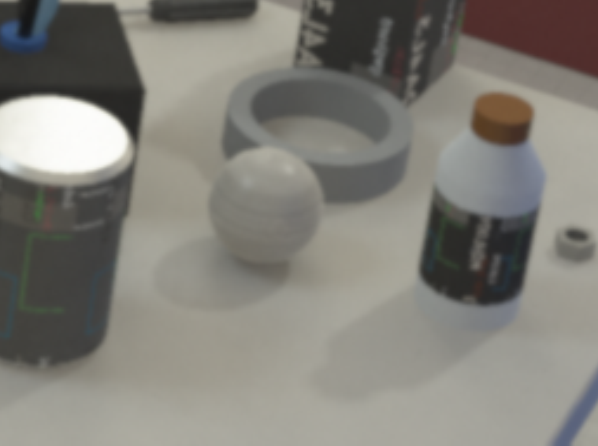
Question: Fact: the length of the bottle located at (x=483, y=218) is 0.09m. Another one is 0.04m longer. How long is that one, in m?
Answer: 0.13

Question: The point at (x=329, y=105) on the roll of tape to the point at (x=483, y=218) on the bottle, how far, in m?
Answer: 0.16

